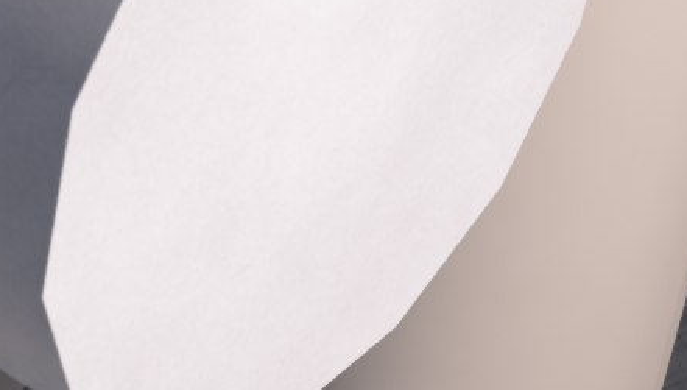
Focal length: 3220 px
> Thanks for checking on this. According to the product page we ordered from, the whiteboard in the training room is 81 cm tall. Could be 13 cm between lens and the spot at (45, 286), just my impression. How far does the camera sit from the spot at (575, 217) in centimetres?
63.2
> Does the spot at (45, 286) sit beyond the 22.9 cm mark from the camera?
Yes.
